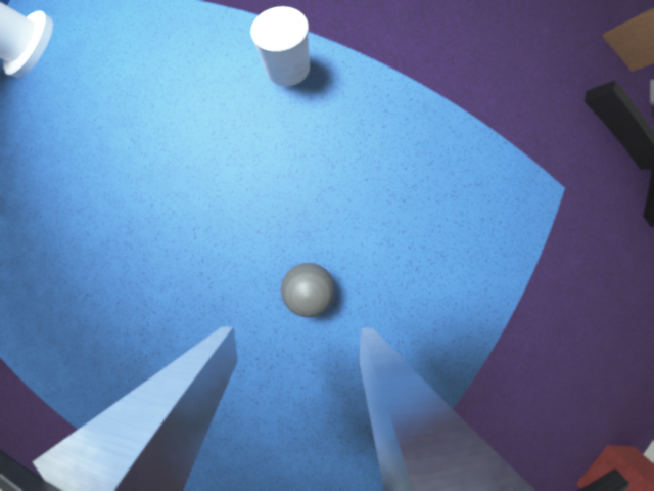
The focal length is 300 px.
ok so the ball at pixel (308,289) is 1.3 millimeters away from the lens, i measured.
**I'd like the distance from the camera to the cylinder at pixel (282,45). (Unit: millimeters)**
156 millimeters.

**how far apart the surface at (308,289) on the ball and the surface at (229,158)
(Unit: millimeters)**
120 millimeters.

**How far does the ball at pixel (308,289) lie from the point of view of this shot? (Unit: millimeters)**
That 1.3 millimeters doesn't fit this picture. I'd estimate 197 millimeters.

